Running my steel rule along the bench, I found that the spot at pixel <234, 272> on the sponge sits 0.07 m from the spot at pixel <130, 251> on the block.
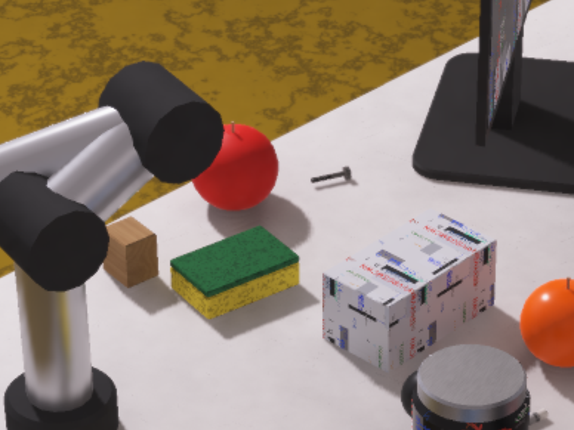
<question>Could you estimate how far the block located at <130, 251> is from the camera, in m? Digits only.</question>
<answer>1.59</answer>
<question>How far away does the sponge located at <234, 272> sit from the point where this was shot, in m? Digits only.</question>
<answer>1.57</answer>
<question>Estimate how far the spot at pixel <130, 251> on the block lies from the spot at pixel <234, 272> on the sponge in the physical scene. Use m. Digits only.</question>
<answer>0.07</answer>
